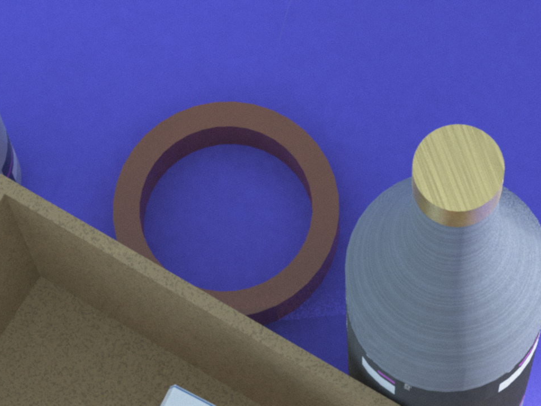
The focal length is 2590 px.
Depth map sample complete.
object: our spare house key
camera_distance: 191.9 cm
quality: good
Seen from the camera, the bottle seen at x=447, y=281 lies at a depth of 90.5 cm.
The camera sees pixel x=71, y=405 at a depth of 113.1 cm.
